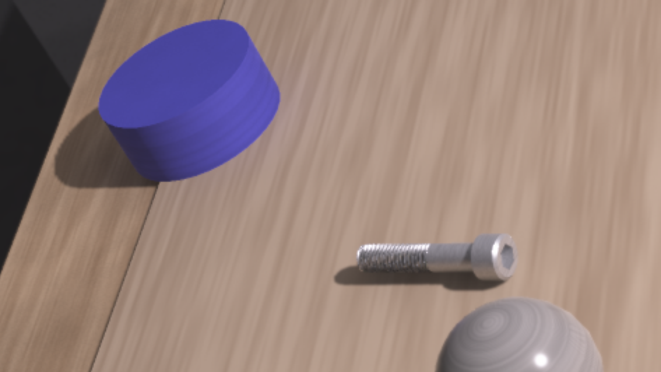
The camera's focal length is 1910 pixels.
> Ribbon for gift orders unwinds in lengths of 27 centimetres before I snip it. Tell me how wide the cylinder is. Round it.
5 centimetres.
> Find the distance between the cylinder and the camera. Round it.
60 centimetres.
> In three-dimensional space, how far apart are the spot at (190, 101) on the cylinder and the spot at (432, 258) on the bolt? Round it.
12 centimetres.
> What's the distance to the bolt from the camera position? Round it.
51 centimetres.
